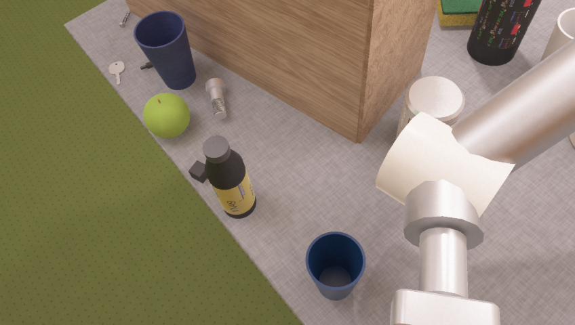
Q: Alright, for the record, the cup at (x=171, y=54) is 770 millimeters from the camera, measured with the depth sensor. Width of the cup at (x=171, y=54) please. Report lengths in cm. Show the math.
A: Depth ≈ 77.0 cm, as given
Endpoints: (150, 62), (187, 37)
Span in the image = √((187 − 150)² + (62 − 37)²) = 45 px
Focal length ≈ 460 px
True span = depth × span in the image ÷ focal length = 77.0 × 45 ÷ 460 = 7.5 cm
